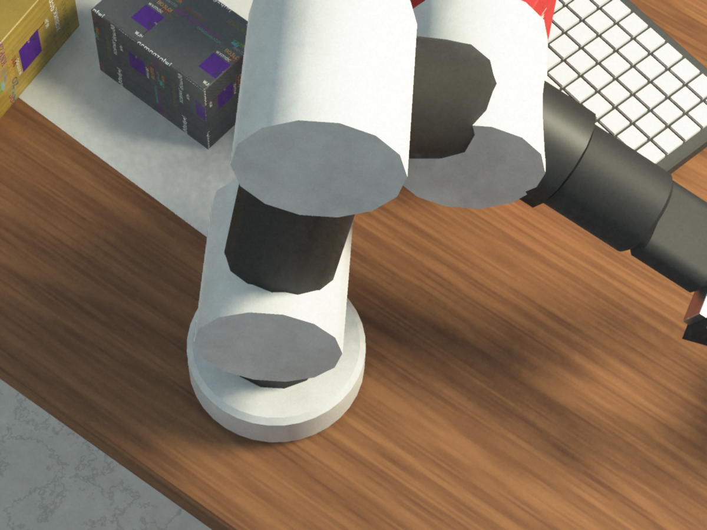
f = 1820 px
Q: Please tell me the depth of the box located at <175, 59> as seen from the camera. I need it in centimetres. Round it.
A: 132
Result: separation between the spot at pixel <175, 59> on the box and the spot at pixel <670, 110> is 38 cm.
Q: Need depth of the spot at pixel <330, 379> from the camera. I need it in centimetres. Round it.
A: 125
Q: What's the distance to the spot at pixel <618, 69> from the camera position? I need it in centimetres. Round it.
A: 141
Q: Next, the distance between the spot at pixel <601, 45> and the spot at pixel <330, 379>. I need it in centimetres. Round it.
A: 37
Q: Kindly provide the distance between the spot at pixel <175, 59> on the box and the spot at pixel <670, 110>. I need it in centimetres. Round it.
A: 38
